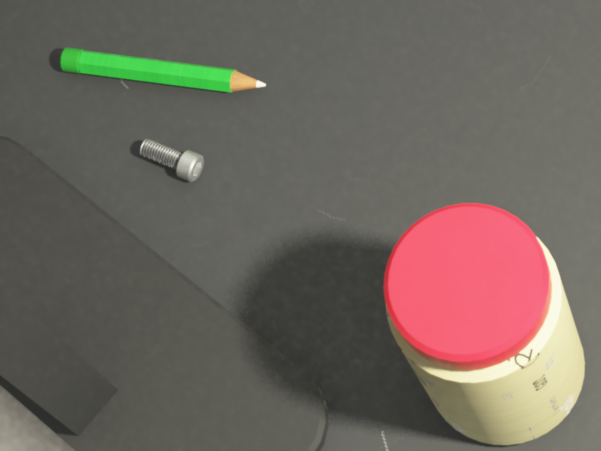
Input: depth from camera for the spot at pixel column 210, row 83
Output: 35.3 in.
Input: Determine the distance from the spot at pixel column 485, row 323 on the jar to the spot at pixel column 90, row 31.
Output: 11.5 in.
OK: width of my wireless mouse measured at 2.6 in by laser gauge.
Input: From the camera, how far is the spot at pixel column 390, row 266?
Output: 28.8 in.
